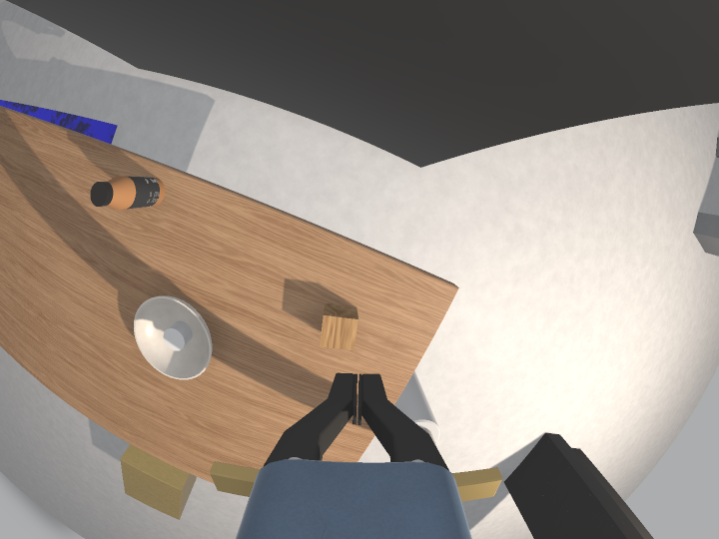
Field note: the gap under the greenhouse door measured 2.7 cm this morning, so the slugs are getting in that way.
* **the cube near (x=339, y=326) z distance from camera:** 41.5 cm
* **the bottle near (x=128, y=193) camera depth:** 30.9 cm
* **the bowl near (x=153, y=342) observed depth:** 43.6 cm
